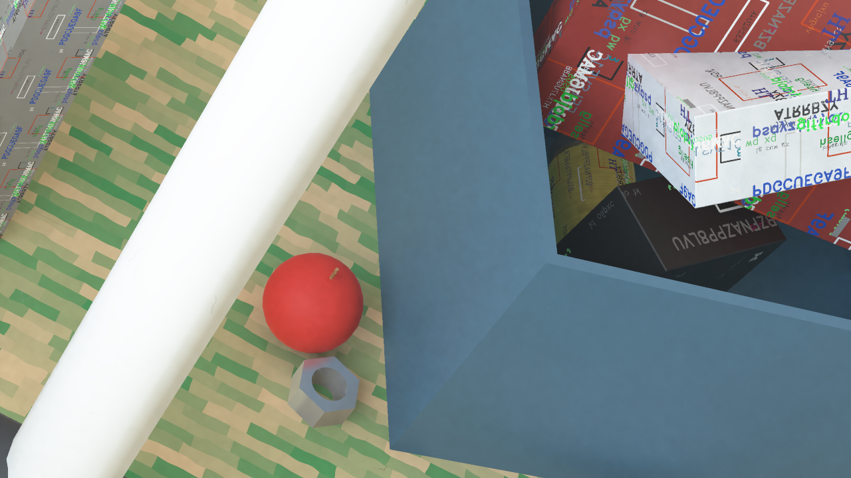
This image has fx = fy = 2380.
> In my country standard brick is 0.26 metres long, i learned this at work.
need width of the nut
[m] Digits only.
0.04
